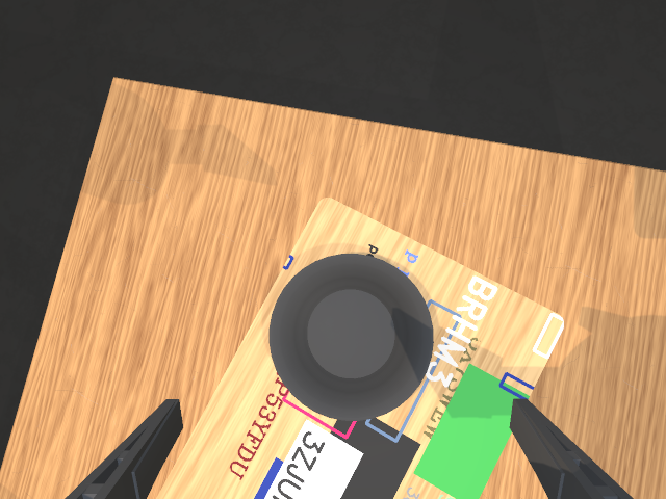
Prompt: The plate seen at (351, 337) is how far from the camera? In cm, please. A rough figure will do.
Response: 36 centimetres

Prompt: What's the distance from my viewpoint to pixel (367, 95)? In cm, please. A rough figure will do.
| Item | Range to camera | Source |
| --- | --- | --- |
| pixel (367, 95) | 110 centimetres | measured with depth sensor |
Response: 110 centimetres

